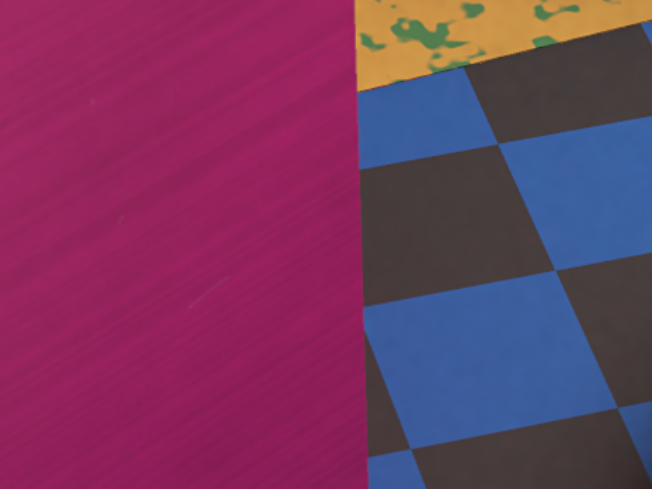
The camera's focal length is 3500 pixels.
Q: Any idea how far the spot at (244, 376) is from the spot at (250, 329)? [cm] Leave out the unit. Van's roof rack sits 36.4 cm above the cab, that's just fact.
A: 0.8
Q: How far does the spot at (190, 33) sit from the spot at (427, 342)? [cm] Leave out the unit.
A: 20
